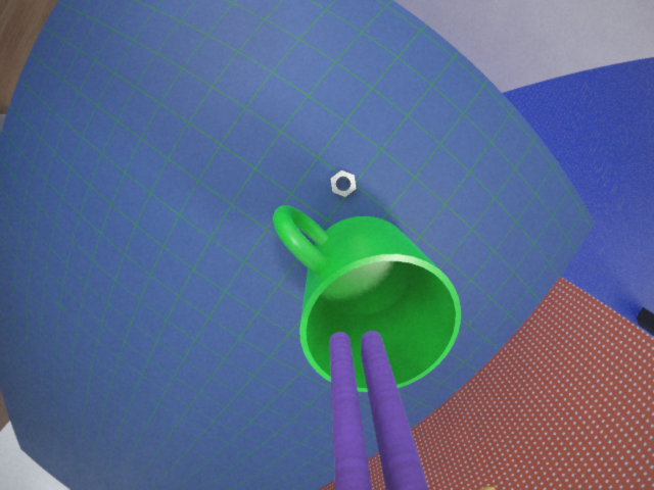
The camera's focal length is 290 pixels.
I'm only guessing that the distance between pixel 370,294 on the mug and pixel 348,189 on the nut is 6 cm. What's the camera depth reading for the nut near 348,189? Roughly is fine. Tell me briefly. The depth is 20 cm.
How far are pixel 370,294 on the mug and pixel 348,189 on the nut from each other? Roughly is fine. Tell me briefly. That's roughly 8 cm.
